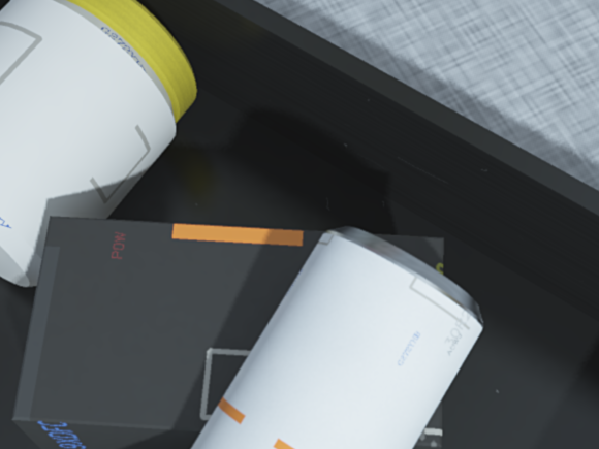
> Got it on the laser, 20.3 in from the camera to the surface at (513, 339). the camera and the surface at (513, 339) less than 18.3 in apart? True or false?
false
